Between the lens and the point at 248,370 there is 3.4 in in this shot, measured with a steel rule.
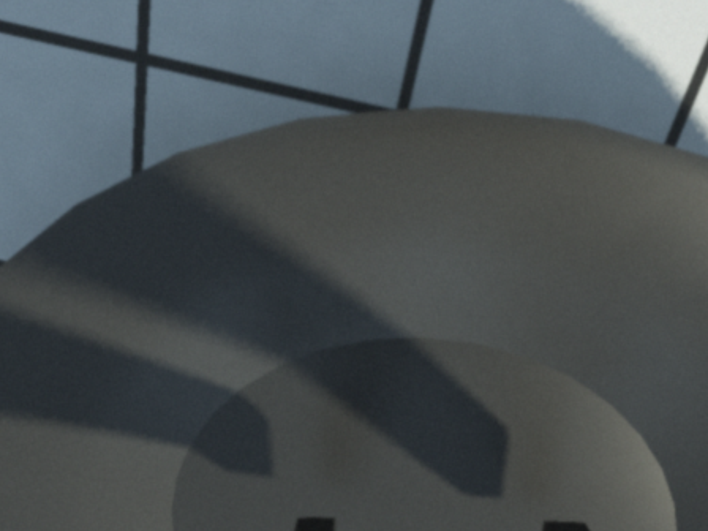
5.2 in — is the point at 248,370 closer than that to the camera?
Yes.
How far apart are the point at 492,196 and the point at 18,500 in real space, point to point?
Straight line: 3.4 in.
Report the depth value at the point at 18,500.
The depth is 3.5 in.
